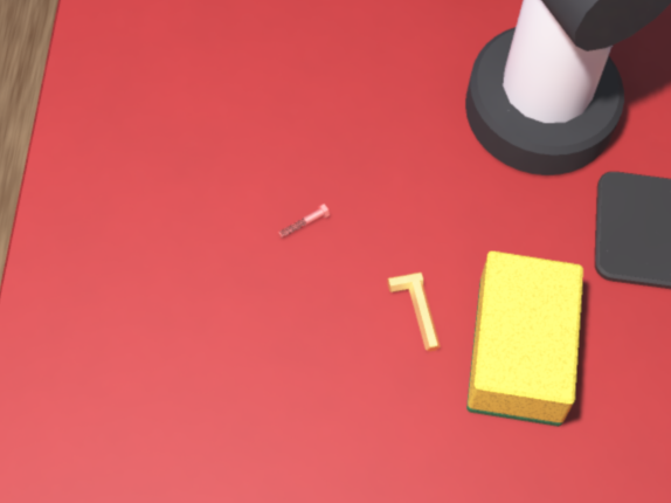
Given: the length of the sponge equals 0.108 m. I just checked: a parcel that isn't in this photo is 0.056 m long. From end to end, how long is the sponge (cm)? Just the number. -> 10.8
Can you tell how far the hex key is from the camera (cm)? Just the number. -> 109.3
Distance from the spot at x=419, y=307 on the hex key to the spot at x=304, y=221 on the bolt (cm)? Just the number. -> 10.5
